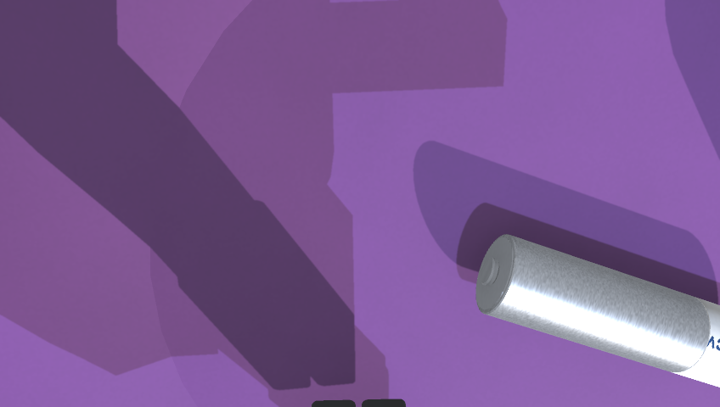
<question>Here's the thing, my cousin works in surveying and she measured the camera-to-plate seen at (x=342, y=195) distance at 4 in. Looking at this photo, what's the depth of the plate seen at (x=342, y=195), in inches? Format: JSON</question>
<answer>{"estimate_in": 4}</answer>
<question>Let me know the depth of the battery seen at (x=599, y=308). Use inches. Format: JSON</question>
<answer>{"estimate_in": 3.7}</answer>
